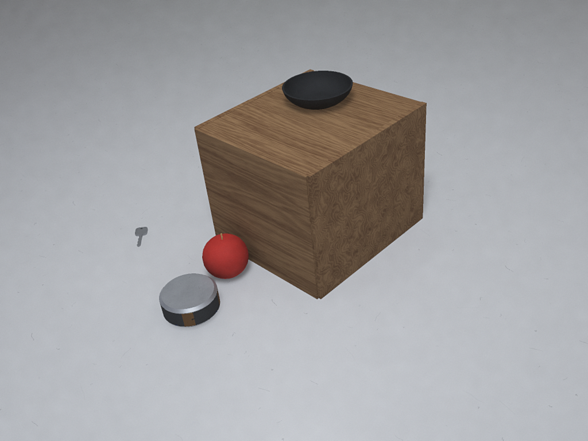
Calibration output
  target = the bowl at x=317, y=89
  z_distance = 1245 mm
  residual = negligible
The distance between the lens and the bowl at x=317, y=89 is 1245 mm.
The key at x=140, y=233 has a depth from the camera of 1359 mm.
